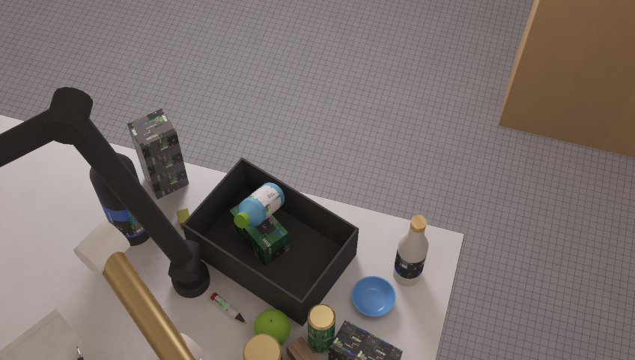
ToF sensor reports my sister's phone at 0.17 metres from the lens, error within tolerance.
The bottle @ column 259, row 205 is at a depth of 1.7 metres.
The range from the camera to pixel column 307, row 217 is 1.8 metres.
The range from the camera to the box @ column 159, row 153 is 1.7 metres.
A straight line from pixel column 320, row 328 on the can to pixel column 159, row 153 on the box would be 0.5 metres long.
